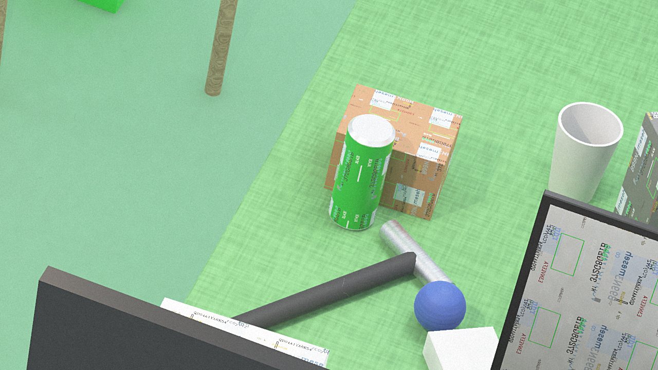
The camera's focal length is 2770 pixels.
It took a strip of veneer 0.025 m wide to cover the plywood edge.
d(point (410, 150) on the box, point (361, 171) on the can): 0.08 m.
